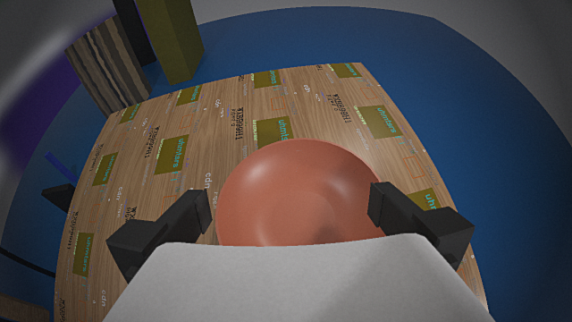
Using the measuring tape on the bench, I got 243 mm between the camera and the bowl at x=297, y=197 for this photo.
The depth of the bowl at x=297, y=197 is 243 mm.
